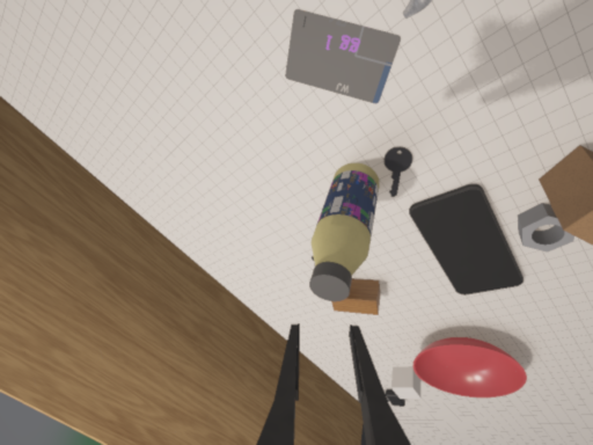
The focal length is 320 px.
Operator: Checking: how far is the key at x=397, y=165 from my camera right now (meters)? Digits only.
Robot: 0.309
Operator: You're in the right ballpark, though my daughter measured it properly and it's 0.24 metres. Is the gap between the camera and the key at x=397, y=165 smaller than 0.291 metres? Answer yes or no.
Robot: Yes.
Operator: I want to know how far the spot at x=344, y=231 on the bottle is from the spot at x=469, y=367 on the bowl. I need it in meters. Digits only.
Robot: 0.301
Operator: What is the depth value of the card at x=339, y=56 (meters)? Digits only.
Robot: 0.205
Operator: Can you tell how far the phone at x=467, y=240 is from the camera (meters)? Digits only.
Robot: 0.261
